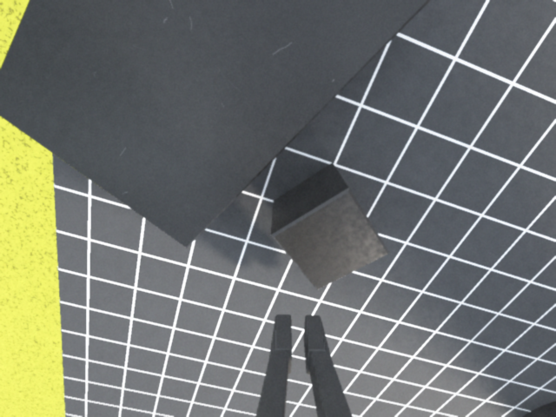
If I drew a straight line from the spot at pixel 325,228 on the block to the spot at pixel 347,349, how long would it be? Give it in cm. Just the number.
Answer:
13.6
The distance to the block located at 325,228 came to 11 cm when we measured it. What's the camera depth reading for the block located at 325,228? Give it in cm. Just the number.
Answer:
11
